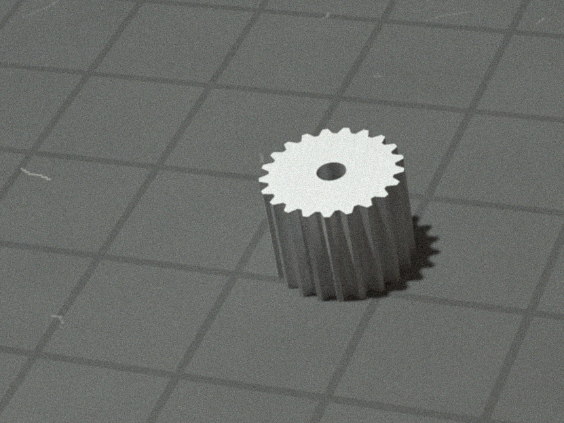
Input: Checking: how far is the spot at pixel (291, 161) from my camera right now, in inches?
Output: The z-distance from the camera to the spot at pixel (291, 161) is 17.5 inches.
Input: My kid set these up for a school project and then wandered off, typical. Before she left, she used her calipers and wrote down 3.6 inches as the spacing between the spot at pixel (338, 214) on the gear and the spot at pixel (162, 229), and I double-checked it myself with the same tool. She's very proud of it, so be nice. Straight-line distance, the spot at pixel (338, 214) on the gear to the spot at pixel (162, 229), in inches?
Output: The distance from the spot at pixel (338, 214) on the gear to the spot at pixel (162, 229) is 3.6 inches.
